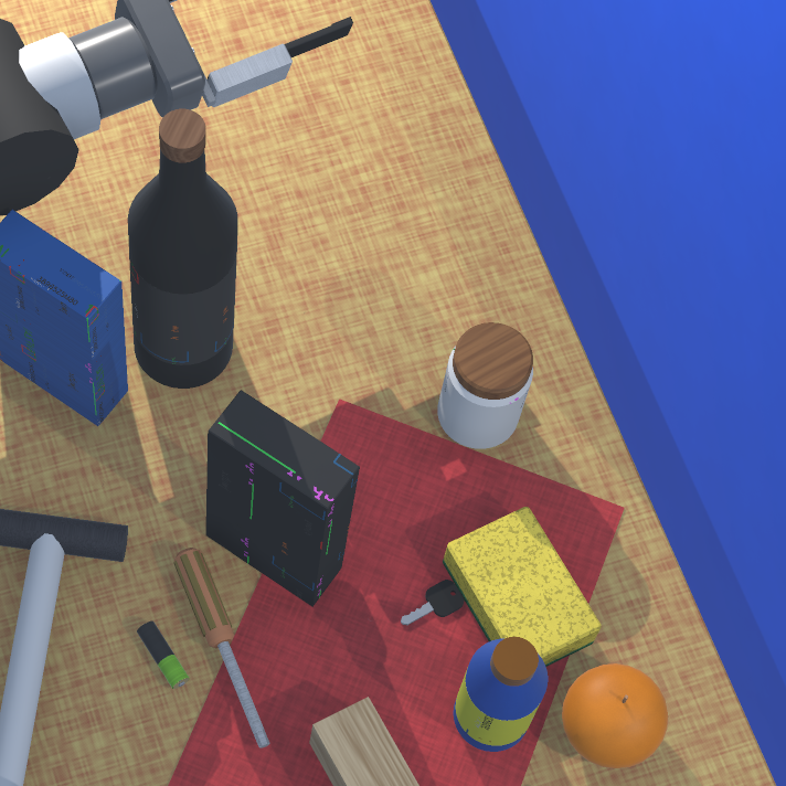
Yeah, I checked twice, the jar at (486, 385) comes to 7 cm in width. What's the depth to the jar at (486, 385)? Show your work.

Real size = 7.0 cm (your figure)
Edges: (446, 372), (524, 398)
Apparent size = sqrt((524 - 446)**2 + (398 - 372)**2) = 82 px
Focal length ~ 2140 px
Depth = focal length * real size / apparent size = 2140 * 7.0 / 82 = 182.7 cm
